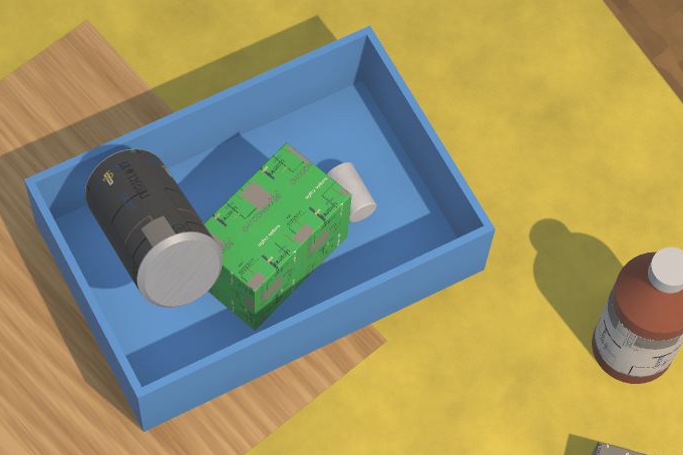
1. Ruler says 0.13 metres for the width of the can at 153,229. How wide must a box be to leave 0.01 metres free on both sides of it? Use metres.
0.15 metres
